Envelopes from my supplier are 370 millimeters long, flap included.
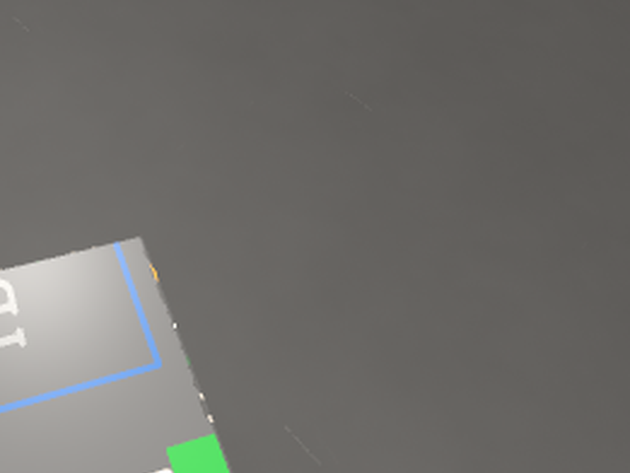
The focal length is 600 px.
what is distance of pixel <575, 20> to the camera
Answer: 418 millimeters
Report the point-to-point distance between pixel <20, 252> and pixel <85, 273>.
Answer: 120 millimeters
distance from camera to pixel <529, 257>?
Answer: 302 millimeters
